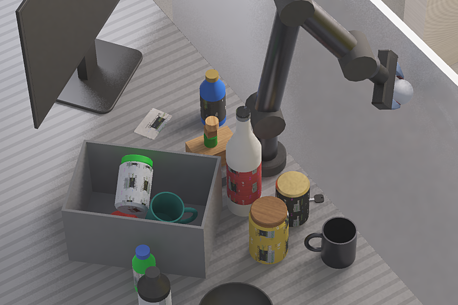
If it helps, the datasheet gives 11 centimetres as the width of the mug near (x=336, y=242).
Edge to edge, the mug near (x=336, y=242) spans 11 centimetres.
